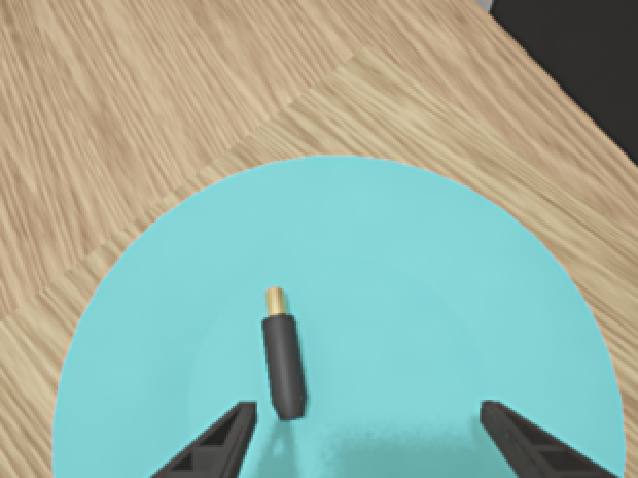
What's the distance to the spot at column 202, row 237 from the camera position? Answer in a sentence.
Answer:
The spot at column 202, row 237 has a depth from the camera of 208 mm.
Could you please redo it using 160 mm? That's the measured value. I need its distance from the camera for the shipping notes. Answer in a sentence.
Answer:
The distance from the camera to the spot at column 202, row 237 is 160 mm.
